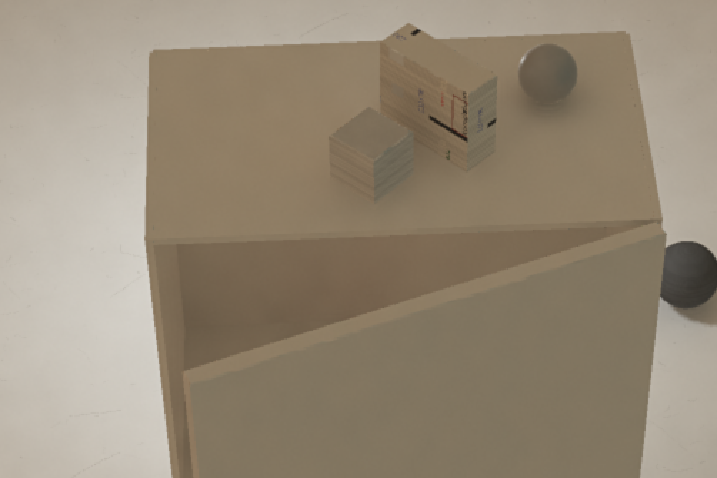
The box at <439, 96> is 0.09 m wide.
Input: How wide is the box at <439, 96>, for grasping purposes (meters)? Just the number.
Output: 0.09
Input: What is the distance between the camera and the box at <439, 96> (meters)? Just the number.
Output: 1.59
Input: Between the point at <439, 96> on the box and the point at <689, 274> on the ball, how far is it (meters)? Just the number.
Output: 0.72
